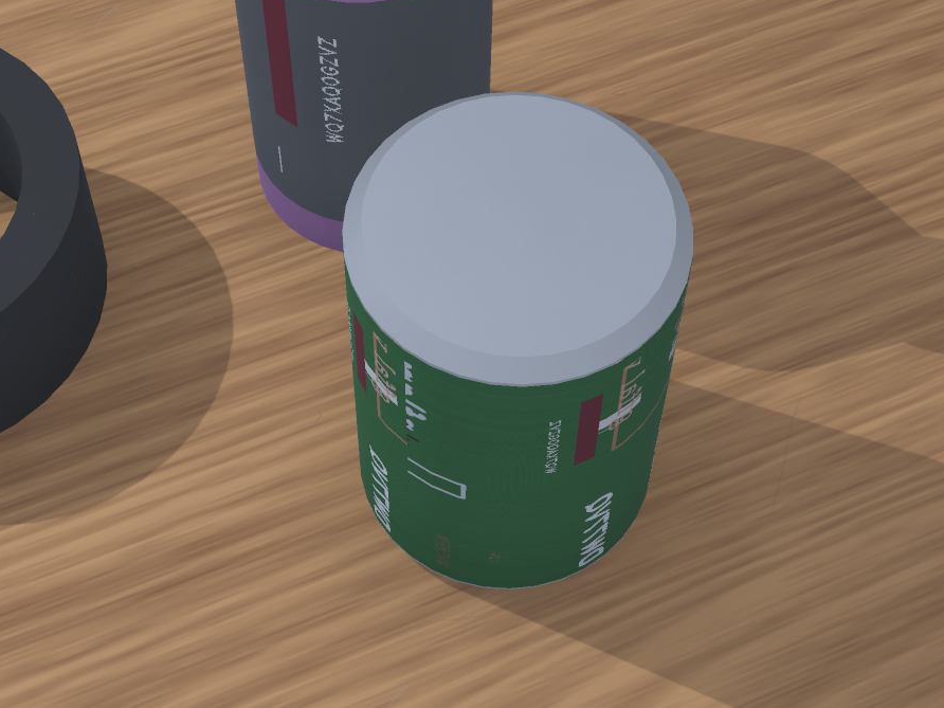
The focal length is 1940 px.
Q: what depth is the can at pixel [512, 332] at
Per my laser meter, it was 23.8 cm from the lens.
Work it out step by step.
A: Depth: about 23.8 cm (given)
Answer: 23.8 cm
